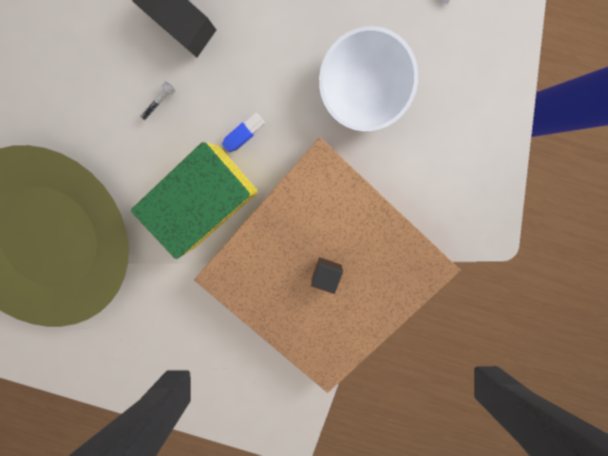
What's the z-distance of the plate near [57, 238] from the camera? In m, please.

Measured from the camera, the plate near [57, 238] is 0.318 meters away.

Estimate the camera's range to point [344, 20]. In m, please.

The range from the camera to point [344, 20] is 0.271 meters.

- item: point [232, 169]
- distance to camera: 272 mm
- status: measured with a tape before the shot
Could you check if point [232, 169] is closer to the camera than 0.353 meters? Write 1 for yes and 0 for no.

1

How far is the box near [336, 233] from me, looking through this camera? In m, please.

Seen from the camera, the box near [336, 233] lies at a depth of 0.278 meters.

